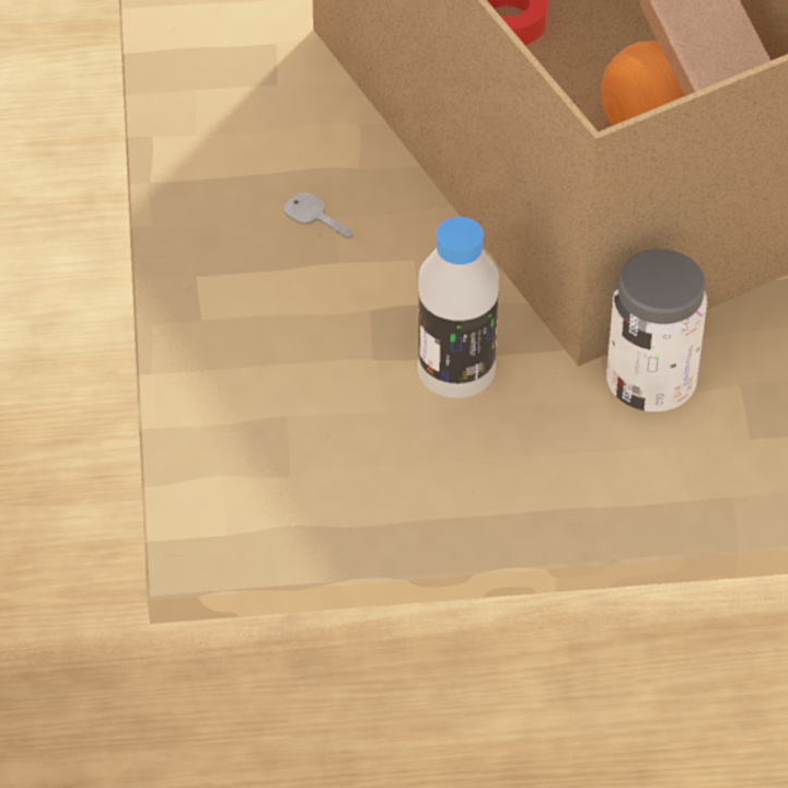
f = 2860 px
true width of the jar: 0.06 m
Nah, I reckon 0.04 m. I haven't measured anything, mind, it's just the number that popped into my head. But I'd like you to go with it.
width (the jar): 0.06 m
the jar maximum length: 0.11 m
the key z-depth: 2.03 m
